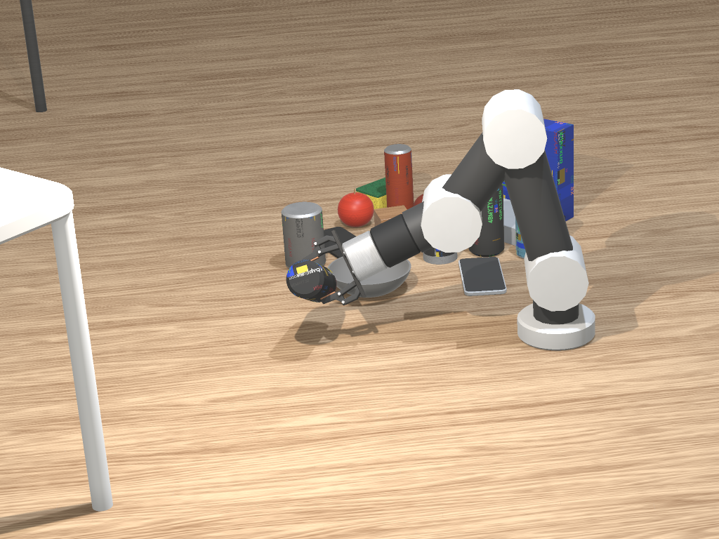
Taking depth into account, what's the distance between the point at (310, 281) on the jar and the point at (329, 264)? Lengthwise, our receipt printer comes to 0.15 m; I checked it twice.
0.41 m
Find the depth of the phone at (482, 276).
2.71 m
